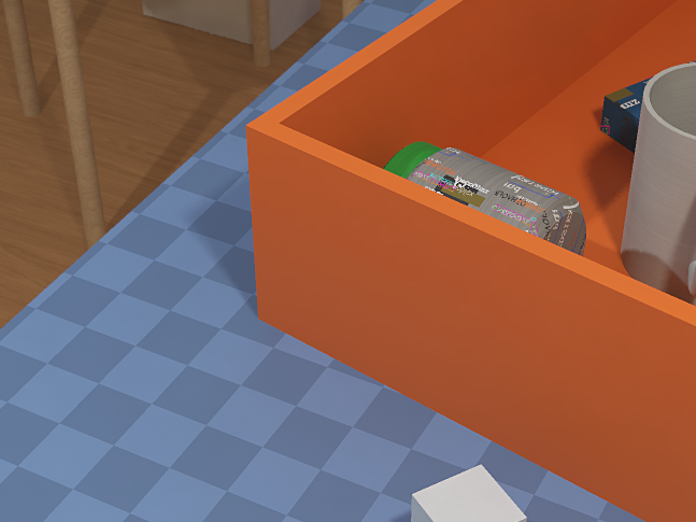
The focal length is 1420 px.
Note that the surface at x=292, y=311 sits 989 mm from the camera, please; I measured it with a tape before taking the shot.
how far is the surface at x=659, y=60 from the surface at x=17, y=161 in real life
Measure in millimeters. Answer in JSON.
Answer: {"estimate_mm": 1868}
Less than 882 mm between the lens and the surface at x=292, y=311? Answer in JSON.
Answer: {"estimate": false}
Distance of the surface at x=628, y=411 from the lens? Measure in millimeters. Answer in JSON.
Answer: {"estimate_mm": 827}
